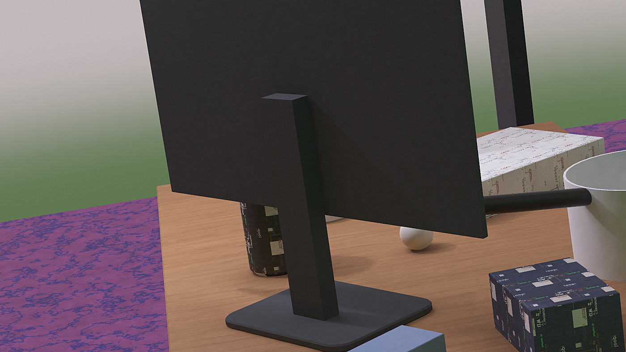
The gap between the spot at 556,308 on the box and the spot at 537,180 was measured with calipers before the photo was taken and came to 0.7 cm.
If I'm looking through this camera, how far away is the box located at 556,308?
1.6 meters
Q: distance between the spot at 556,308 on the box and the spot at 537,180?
Roughly 0.7 meters. The 0.7 cm figure must have the wrong number or unit.
